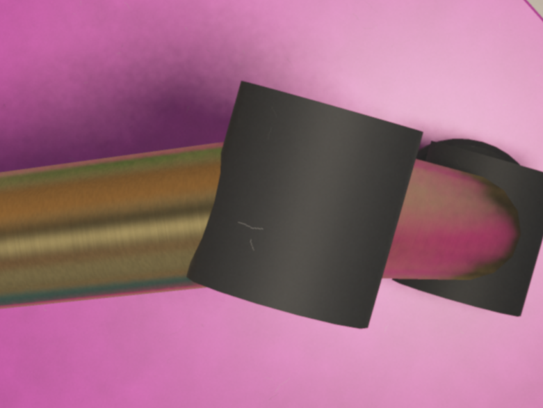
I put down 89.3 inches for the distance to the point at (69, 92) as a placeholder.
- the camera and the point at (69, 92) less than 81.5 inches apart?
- yes
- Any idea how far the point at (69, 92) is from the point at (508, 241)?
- 15.2 inches
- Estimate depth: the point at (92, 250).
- 44 inches
